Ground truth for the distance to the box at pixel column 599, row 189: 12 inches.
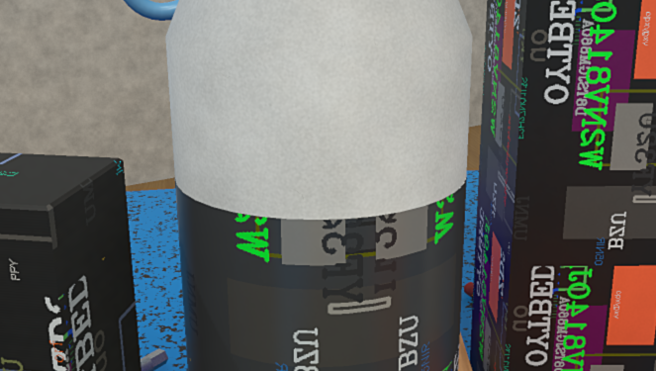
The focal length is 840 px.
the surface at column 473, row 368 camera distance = 16 inches
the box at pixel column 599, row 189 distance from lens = 12 inches
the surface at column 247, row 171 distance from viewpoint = 8 inches
